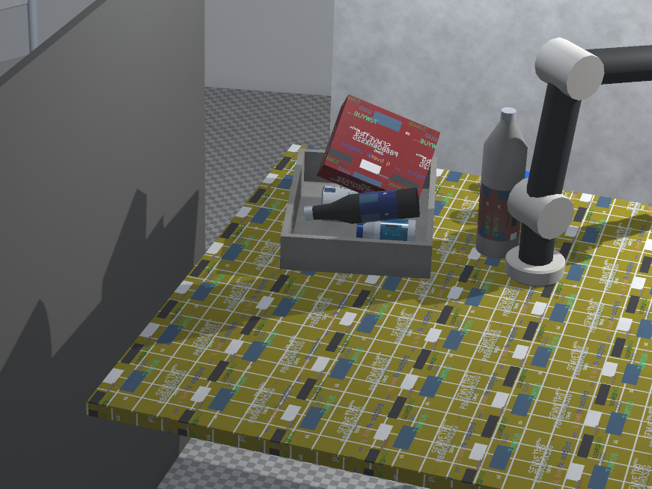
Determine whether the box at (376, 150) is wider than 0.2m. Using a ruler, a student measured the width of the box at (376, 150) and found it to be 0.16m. No
